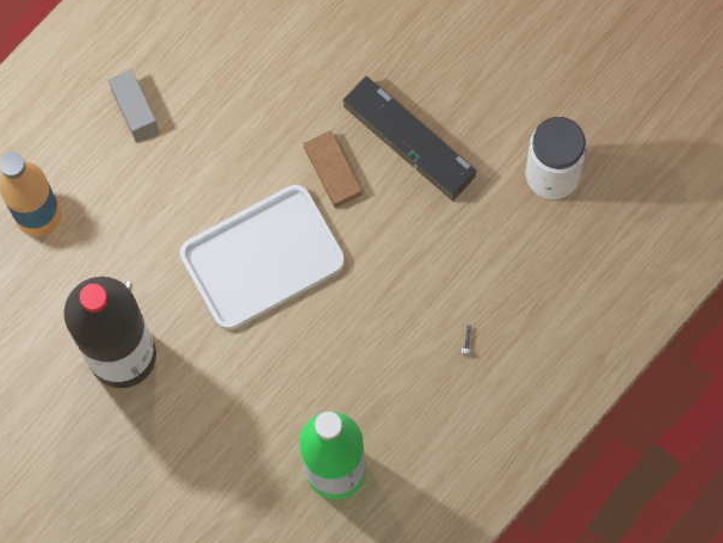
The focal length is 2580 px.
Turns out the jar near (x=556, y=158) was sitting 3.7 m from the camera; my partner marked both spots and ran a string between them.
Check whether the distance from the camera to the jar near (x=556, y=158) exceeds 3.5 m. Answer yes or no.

Yes.

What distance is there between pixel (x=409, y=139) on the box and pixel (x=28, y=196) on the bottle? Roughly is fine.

It comes to 0.6 m.

